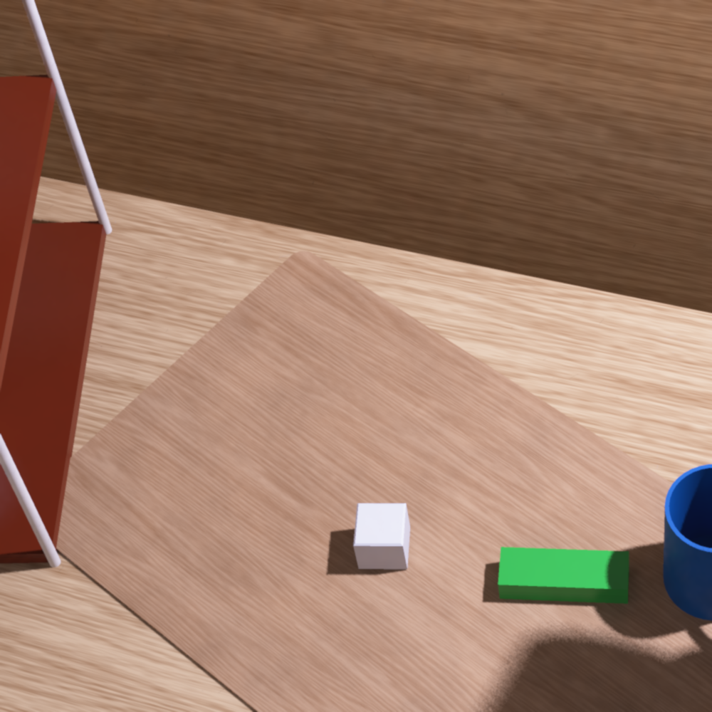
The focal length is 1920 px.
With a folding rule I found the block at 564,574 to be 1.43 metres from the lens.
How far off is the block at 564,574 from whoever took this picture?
1.43 metres
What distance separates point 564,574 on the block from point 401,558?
0.12 metres
